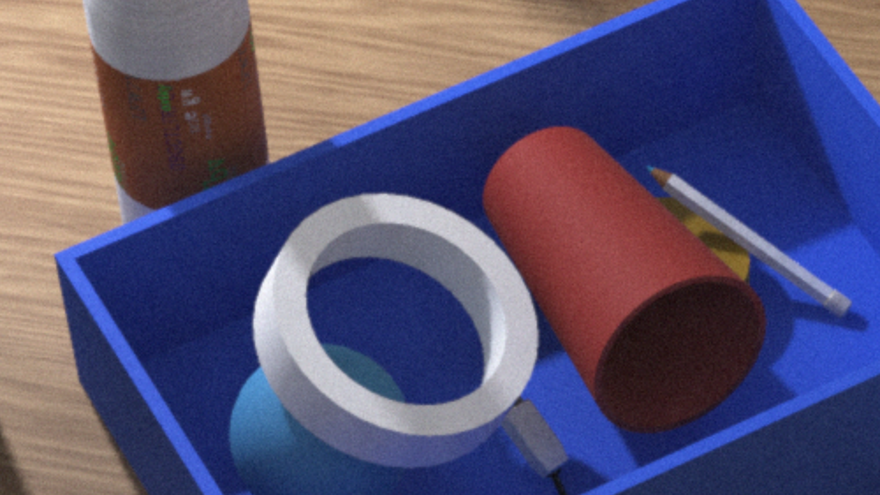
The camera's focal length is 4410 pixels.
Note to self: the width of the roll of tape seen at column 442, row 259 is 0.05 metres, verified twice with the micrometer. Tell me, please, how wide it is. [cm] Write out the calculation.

Actual size ≈ 5.0 cm (as stated)
So the width is 5.0 cm.
